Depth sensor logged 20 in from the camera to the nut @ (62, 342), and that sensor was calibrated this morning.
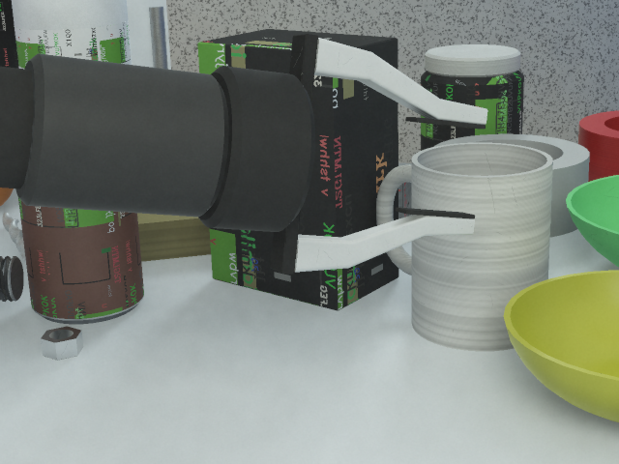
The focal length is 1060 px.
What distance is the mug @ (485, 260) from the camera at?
approx. 19.3 in
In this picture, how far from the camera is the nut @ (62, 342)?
20 in
